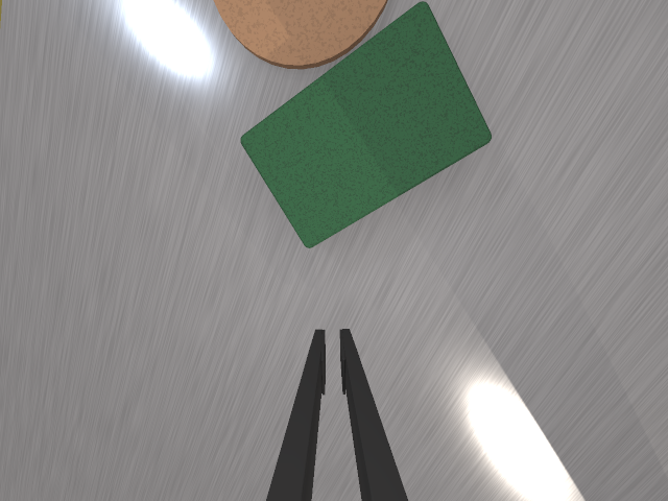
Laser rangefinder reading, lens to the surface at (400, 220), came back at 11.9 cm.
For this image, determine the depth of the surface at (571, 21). ~9.6 cm
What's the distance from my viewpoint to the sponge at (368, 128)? ~9.2 cm
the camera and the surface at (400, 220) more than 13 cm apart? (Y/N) N
